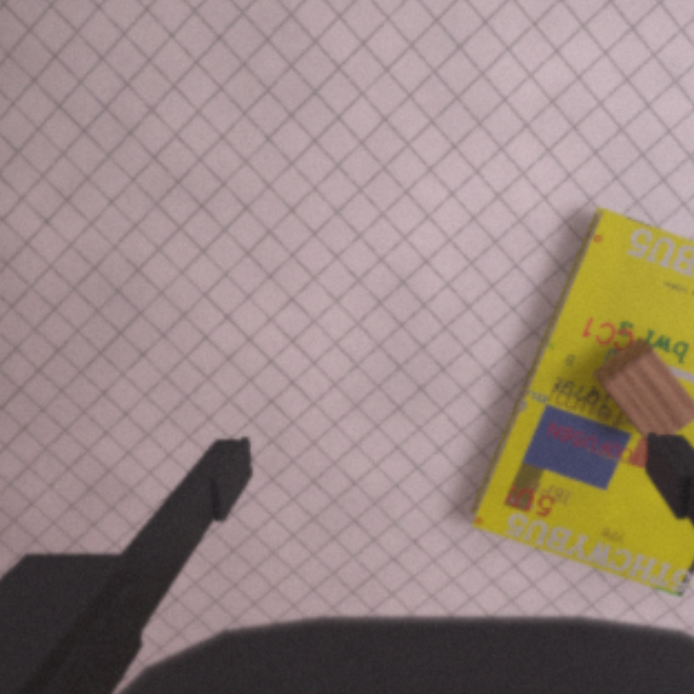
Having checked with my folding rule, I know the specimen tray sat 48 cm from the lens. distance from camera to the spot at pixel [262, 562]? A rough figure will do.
38 cm
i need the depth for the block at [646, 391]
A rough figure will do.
28 cm
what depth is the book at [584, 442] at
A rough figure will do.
32 cm
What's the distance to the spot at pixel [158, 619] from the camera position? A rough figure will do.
41 cm
